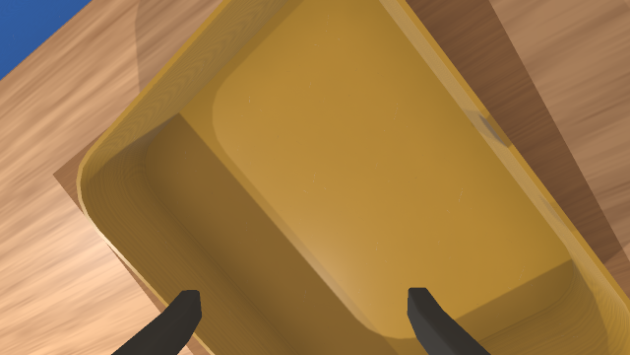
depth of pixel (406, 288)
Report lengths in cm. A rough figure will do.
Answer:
That's 29 cm.
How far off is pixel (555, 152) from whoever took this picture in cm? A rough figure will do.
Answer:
About 25 cm from the camera.
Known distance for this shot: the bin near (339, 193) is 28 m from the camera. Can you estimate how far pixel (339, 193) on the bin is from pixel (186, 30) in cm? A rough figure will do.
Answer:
Around 17 cm.
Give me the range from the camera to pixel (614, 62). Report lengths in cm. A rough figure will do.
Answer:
I'd say 23 cm.
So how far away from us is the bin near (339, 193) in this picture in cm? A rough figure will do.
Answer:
That 28 m doesn't fit this picture. I'd estimate 28 cm.
